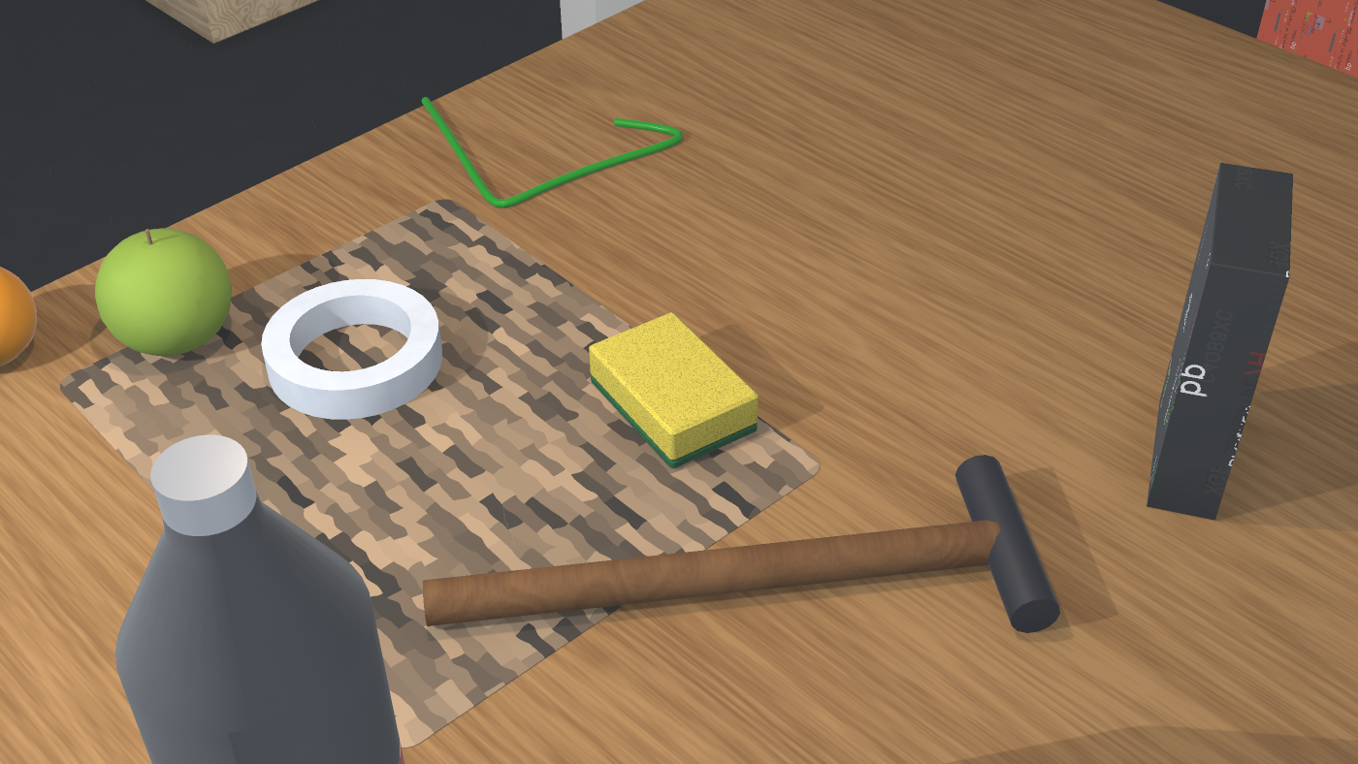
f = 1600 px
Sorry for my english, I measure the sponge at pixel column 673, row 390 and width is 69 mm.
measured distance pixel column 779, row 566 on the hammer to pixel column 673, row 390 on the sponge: 147 mm
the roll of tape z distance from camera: 971 mm
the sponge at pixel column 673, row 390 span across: 69 mm
